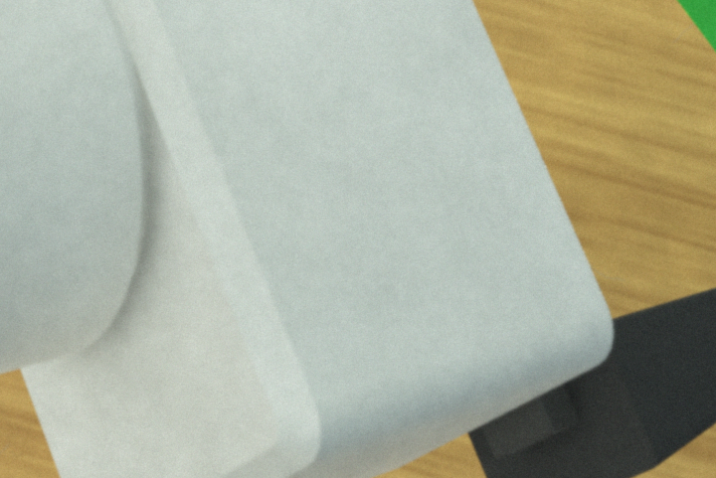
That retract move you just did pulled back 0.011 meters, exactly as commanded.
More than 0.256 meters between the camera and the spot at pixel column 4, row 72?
Nope
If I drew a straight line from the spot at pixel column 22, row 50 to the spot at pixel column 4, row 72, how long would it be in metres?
0.004 meters
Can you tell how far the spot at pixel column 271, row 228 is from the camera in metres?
0.206 meters
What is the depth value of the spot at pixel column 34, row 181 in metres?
0.198 meters
